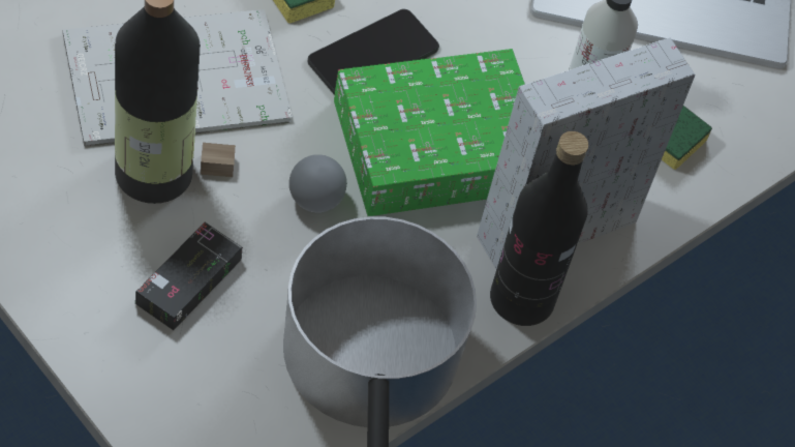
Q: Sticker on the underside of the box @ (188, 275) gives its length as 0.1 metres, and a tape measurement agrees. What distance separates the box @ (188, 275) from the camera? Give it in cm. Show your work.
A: Physical size = 10.0 cm (from the question)
Opposite edges: (151, 314), (227, 237)
Size in the image = sqrt((227 - 151)^2 + (314 - 237)^2) = 108 px
Focal length: about 1950 px
Distance from the camera = focal length * physical size / size in the image = 1950 * 10.0 / 108 = 180.6 cm
